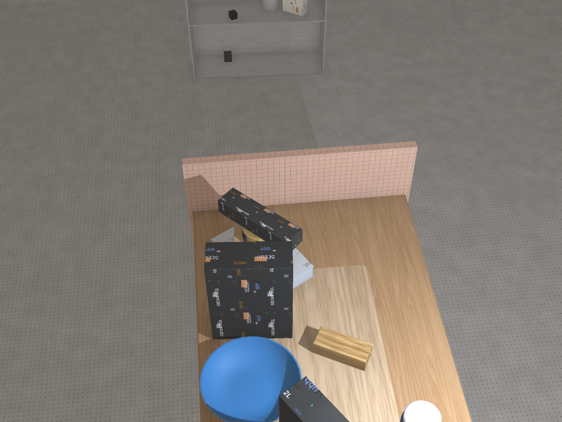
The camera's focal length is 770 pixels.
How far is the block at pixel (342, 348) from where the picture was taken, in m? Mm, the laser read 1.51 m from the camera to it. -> From what you told me, 1.51 m.
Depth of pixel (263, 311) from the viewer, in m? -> The depth is 1.5 m.
